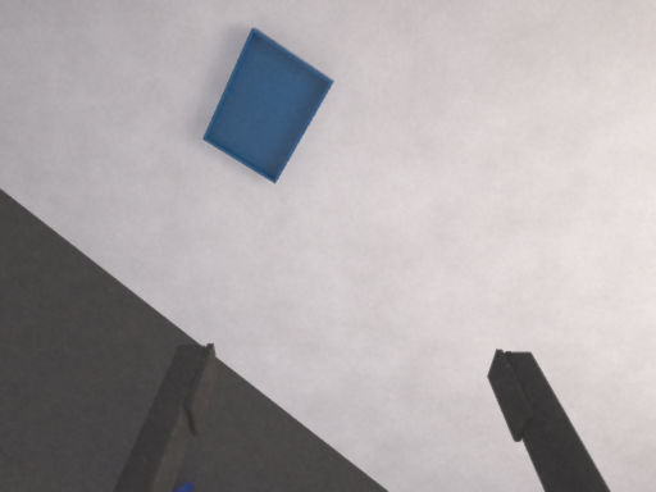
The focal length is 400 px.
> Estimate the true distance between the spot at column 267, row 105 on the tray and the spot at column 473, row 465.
around 512 millimetres
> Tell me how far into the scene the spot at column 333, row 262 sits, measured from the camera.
around 411 millimetres
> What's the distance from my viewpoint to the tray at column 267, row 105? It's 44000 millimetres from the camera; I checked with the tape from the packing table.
It looks closer to 344 millimetres, so I'd double-check that 44000 millimetres.
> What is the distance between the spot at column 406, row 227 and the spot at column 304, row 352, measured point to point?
around 198 millimetres
